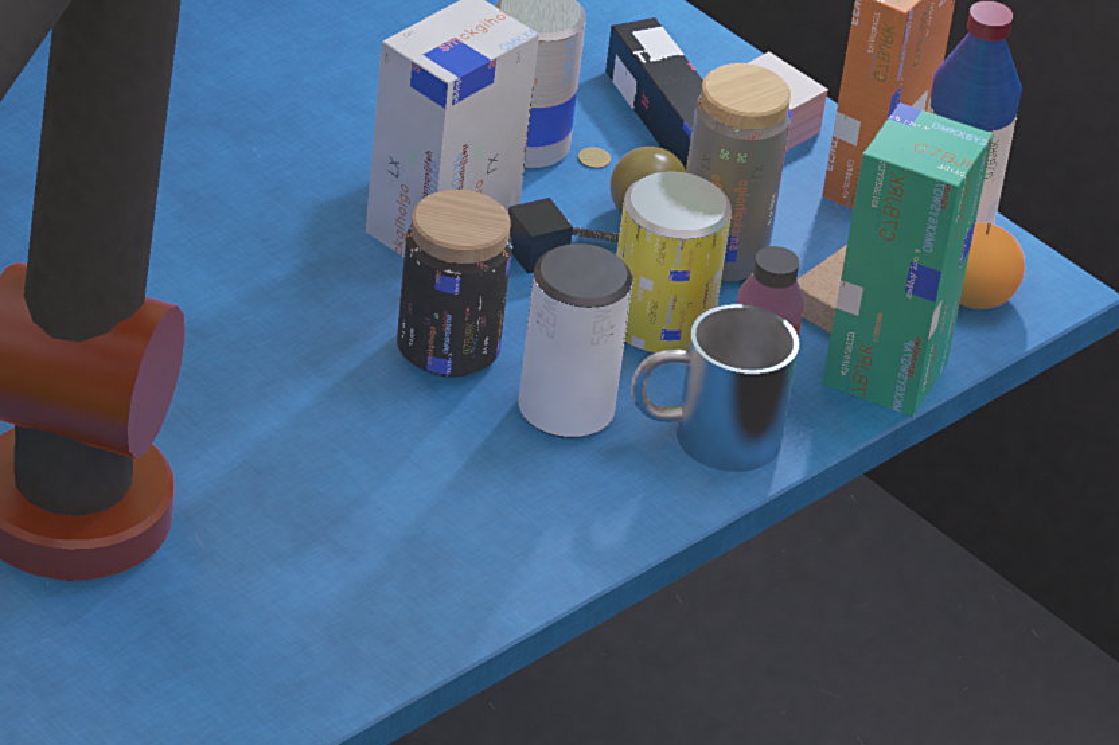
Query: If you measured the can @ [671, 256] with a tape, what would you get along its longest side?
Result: 12 cm
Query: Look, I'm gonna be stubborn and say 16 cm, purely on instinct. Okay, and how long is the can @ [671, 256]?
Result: 12 cm
